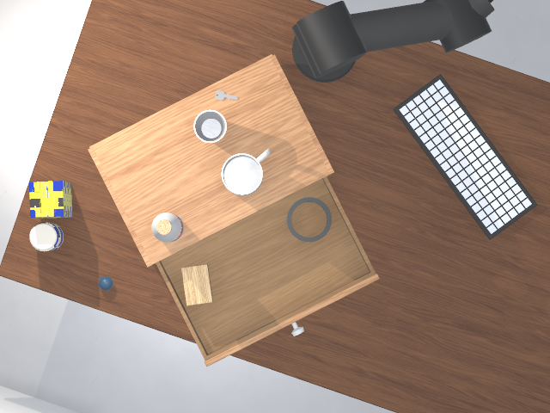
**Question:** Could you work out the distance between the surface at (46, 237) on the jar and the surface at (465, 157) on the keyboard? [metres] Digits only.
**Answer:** 0.93

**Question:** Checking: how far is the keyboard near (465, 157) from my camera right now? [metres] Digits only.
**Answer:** 4.73

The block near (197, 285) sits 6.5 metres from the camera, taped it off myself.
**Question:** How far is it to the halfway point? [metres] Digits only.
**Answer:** 3.25

